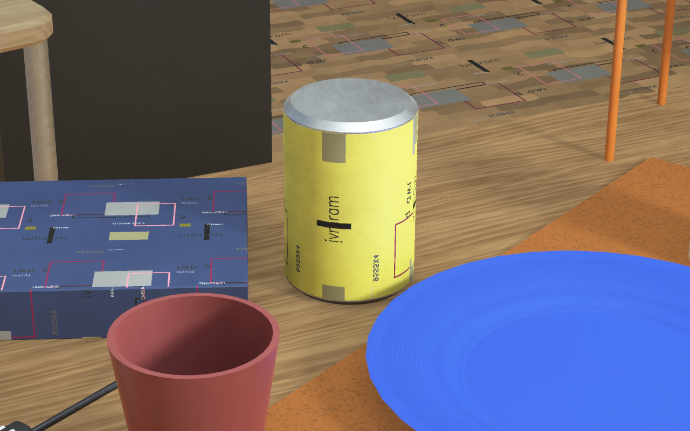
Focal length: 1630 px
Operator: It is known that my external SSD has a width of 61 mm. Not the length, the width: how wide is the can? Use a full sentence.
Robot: In reality, the can is 73 mm wide.
